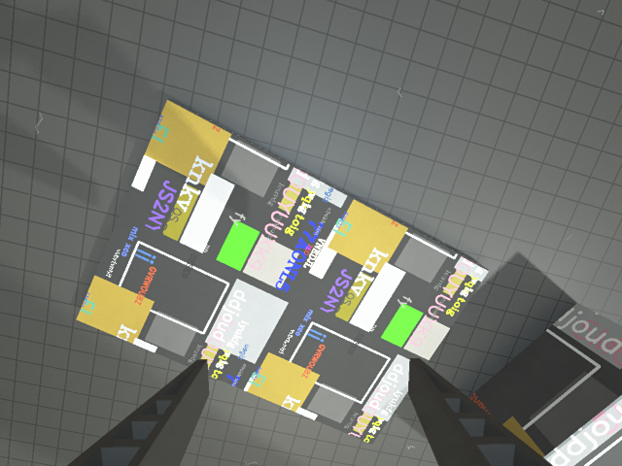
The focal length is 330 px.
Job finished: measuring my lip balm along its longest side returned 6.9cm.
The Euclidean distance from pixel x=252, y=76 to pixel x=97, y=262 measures 14.3cm.
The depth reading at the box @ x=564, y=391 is 18.7cm.
